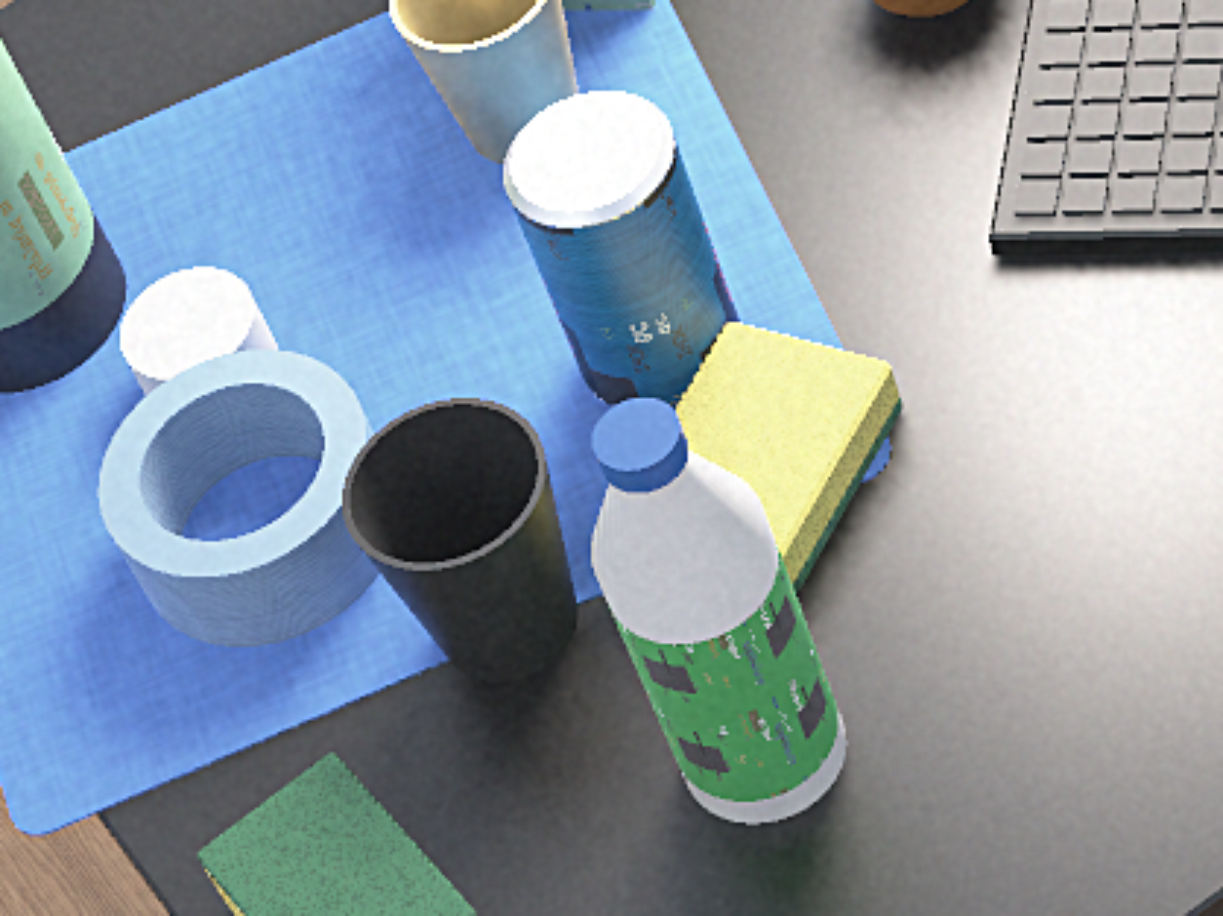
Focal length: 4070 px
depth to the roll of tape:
162 cm
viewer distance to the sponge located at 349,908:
146 cm
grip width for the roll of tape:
10 cm
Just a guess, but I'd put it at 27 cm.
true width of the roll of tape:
10 cm
